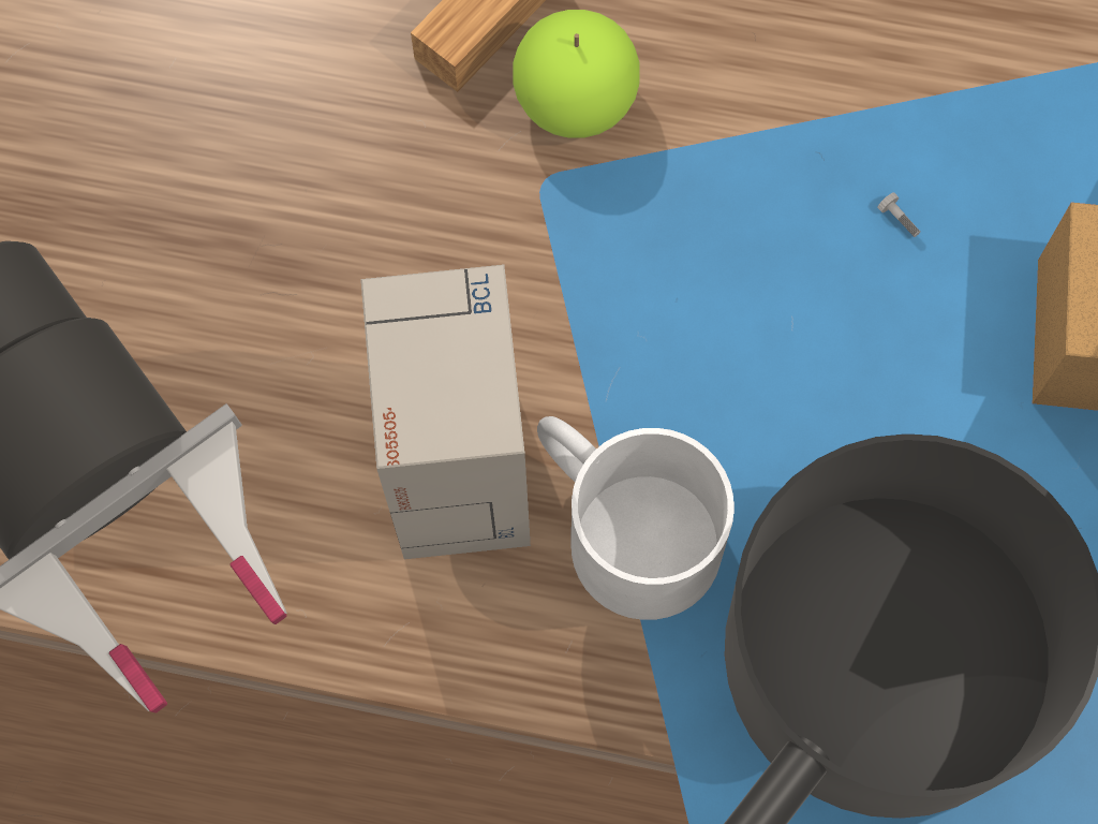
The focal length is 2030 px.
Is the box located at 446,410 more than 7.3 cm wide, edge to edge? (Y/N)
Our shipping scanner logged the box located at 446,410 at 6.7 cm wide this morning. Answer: N
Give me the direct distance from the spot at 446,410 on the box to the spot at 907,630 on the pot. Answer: roughly 29.4 cm
